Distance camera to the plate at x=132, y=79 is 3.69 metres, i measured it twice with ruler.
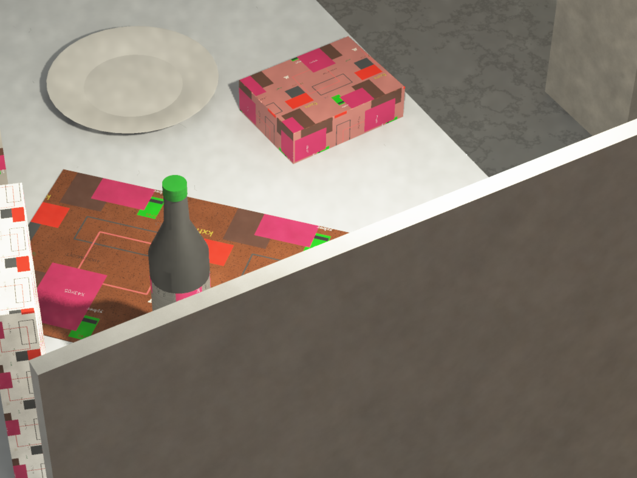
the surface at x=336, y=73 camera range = 3.59 metres
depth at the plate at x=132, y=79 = 3.69 metres
